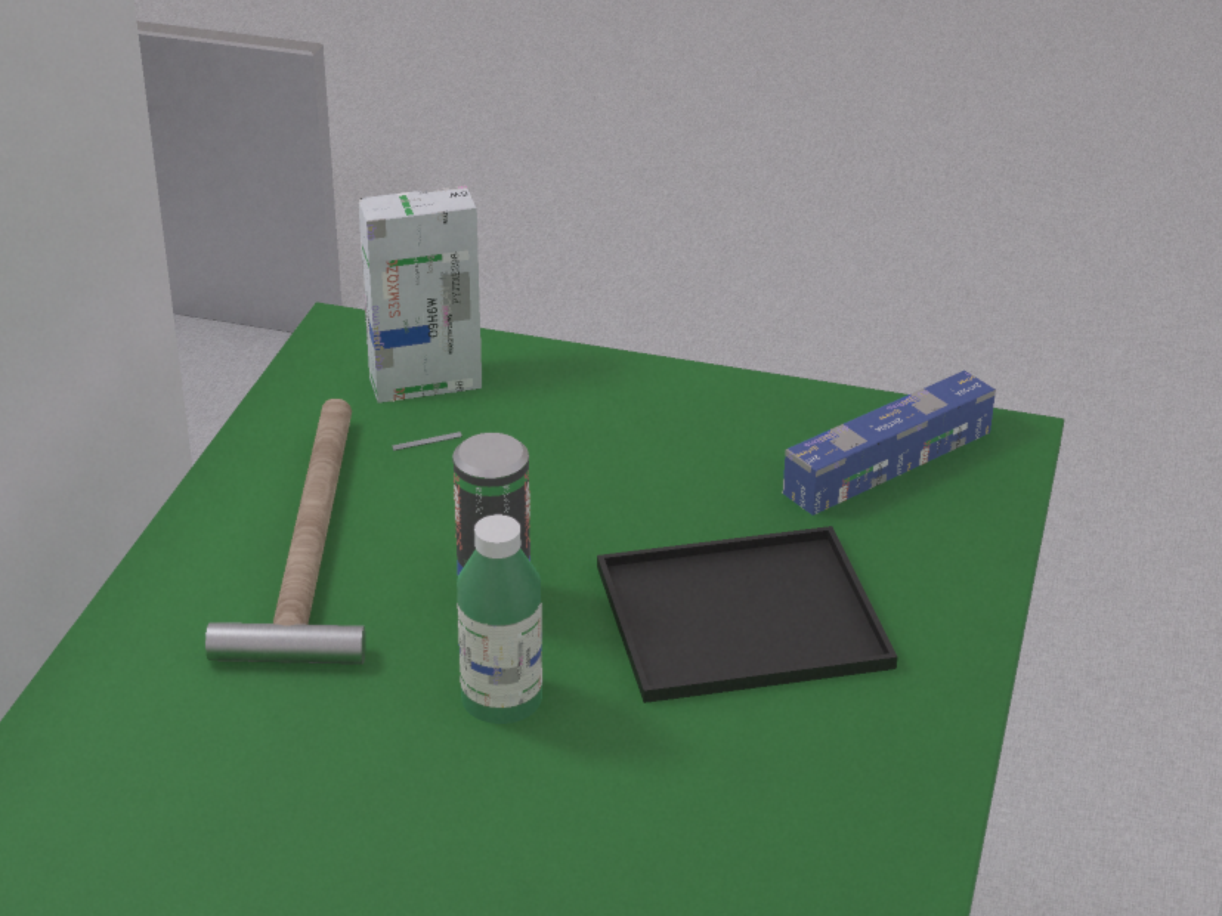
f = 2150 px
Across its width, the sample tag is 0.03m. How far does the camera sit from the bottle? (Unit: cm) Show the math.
Physical size ≈ 5.4 cm
Edge pixels: (459, 620), (540, 618)
Size in pixels = √((540 - 459)² + (620 - 618)²) = 81 px
Distance from the camera = focal length × physical size / size in pixels = 2150 × 5.4 / 81 = 143.3 cm
